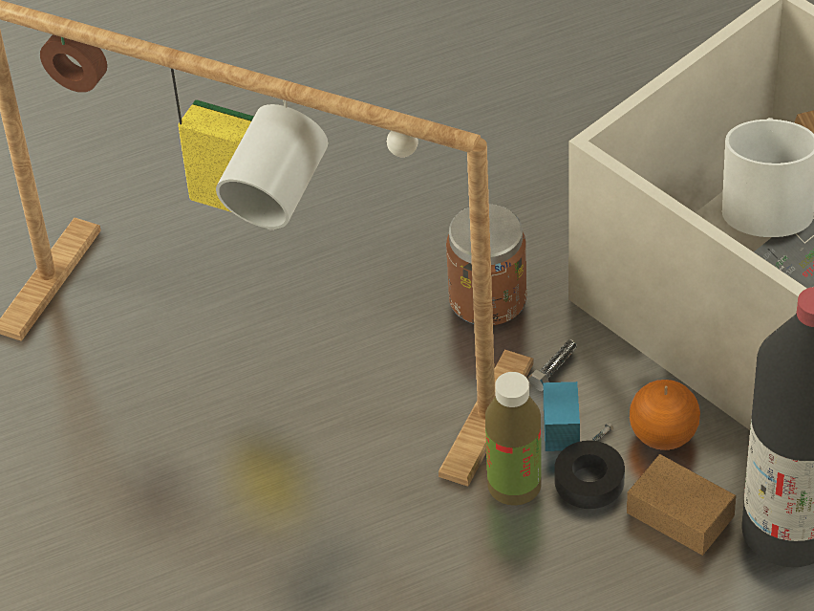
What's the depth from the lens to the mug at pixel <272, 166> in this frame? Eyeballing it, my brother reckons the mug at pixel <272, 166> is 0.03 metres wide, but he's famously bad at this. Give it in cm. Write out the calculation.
Physical size ≈ 6.8 cm
Opposite edges: (237, 147), (307, 184)
Size in the image = √((307 − 237)² + (184 − 147)²) = 79 px
Focal length ≈ 2440 px
Depth = focal length × physical size ÷ size in the image = 2440 × 6.8 ÷ 79 = 210.0 cm
